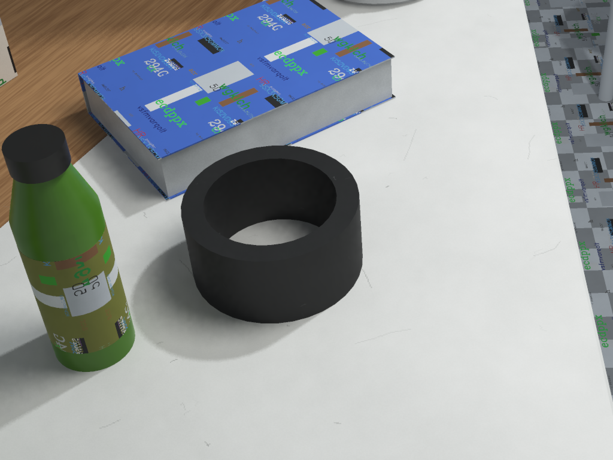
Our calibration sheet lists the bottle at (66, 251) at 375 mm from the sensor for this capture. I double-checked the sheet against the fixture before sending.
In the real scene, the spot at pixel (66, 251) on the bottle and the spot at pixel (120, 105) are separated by 152 mm, point to point.
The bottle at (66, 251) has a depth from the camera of 375 mm.
